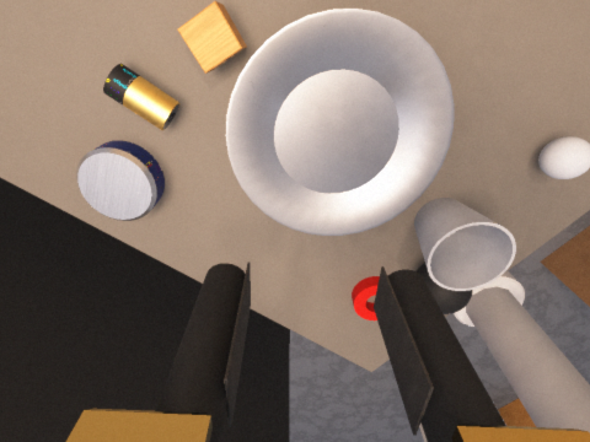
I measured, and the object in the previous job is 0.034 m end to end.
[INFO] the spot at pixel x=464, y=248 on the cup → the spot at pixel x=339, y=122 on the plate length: 0.206 m.
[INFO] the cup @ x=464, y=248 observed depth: 0.391 m.
